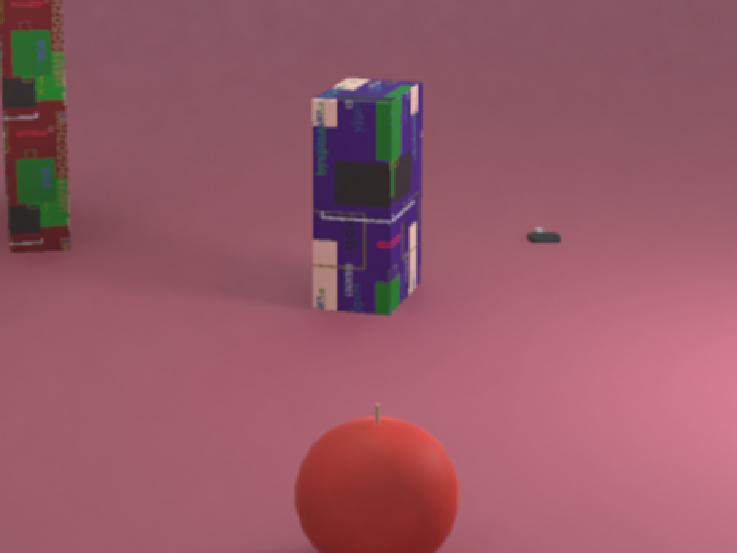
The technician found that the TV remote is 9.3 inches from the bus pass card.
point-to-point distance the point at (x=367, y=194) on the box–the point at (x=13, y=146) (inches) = 13.4
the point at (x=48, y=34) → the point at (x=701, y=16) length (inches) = 65.4
